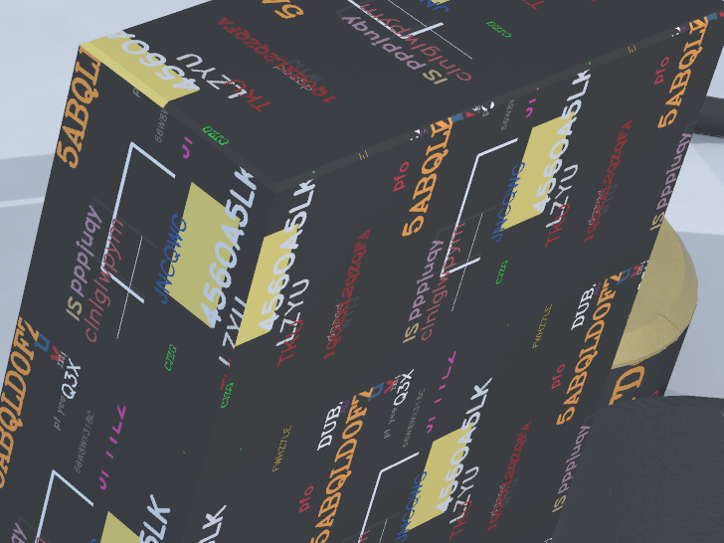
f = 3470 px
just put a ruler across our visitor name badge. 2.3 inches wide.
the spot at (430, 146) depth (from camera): 17.7 inches
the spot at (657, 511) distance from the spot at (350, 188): 7.2 inches
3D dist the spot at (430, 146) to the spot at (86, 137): 1.8 inches
